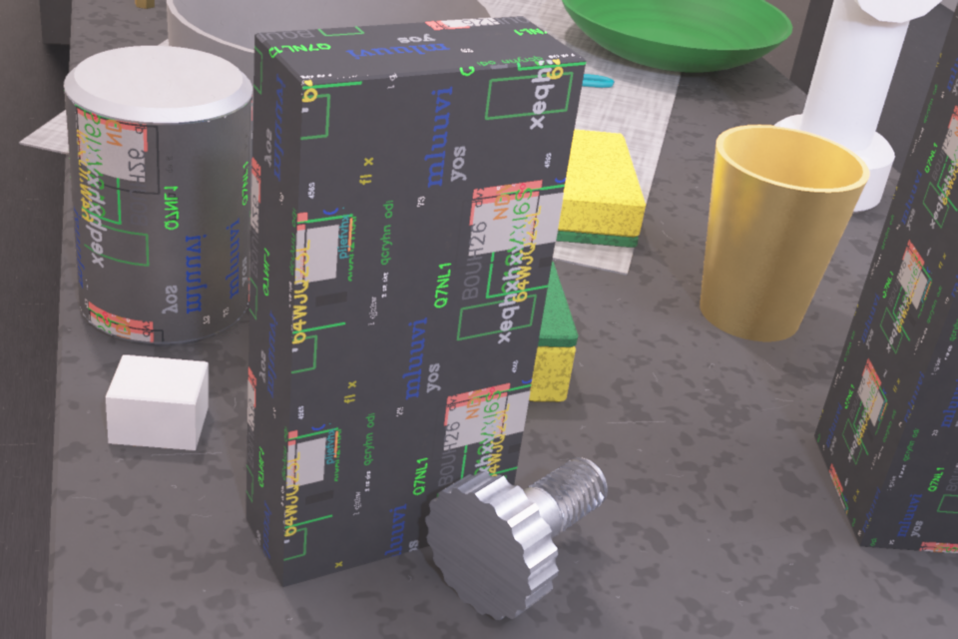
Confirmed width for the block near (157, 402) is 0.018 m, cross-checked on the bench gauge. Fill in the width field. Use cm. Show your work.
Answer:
Physical size ≈ 1.8 cm (given)
Answer: 1.8 cm
